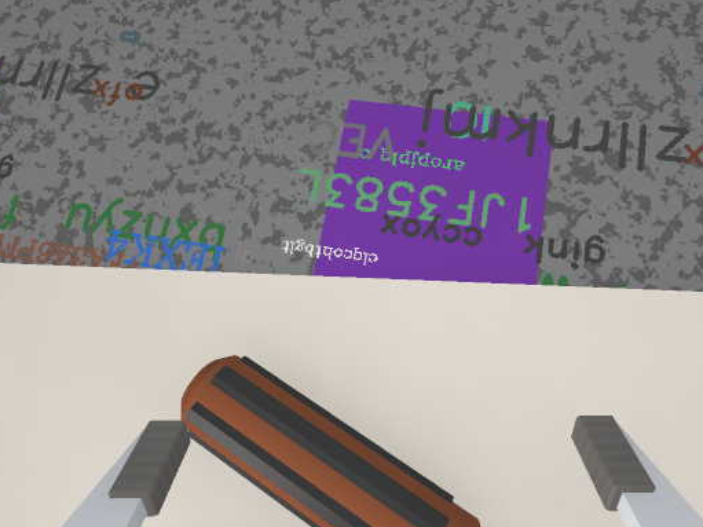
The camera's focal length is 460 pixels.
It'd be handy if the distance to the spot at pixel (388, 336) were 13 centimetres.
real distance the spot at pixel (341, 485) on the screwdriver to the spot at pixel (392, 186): 8 centimetres
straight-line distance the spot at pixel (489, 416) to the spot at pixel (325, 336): 5 centimetres
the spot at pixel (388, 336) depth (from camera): 12 centimetres
